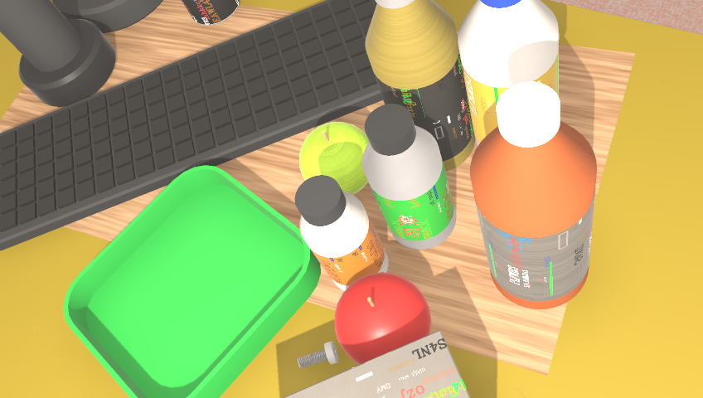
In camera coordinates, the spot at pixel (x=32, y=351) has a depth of 56 cm.
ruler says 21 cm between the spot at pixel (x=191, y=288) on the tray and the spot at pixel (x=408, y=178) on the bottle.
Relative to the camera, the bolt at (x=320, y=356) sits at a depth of 48 cm.
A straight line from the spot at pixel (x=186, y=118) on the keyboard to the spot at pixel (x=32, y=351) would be 23 cm long.
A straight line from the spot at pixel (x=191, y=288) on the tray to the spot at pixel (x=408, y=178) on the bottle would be 21 cm long.
